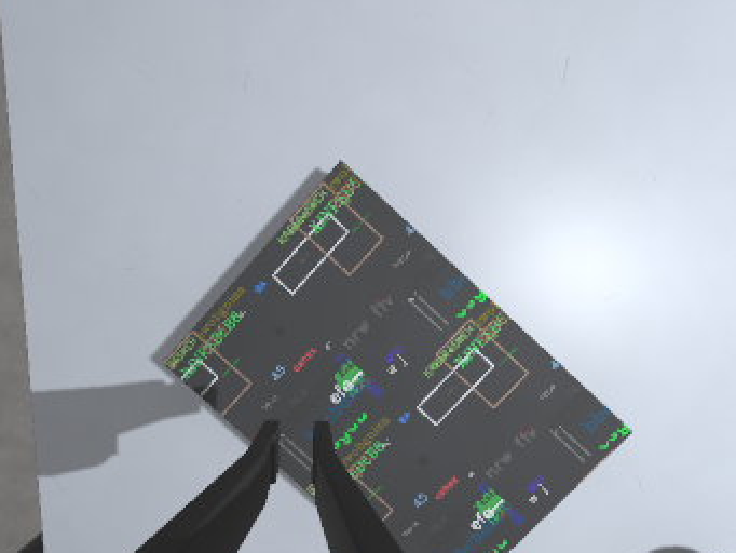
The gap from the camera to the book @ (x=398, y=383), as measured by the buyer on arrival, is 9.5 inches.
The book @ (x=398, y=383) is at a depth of 9.5 inches.
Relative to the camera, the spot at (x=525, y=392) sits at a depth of 9.7 inches.
